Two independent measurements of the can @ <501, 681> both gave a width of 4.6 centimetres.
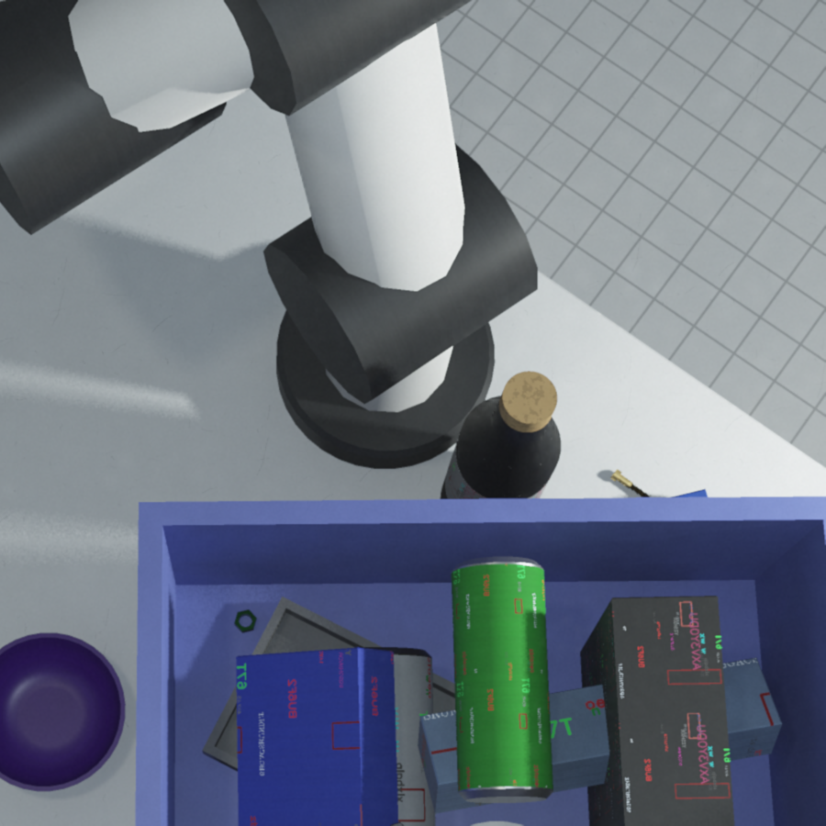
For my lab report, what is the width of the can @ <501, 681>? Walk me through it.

Actual size: about 4.6 cm, as given
So the width is 4.6 cm.
